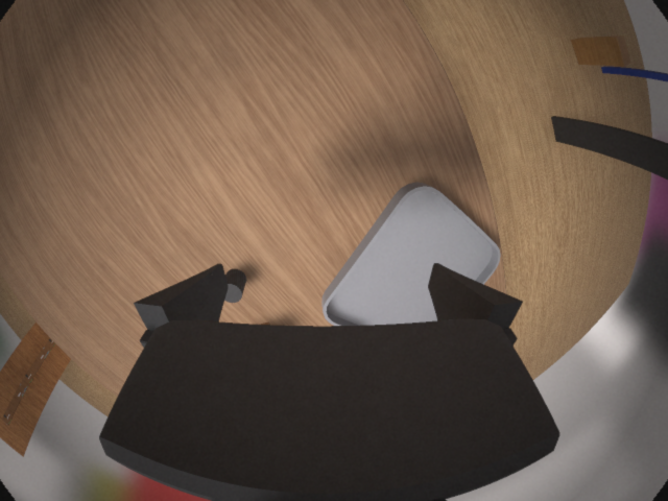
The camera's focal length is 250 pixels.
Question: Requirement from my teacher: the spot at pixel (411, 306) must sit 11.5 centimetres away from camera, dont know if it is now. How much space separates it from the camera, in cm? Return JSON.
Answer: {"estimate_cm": 24.9}

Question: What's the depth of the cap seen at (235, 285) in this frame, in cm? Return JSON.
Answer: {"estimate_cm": 18.9}

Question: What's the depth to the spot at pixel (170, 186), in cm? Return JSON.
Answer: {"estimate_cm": 16.6}

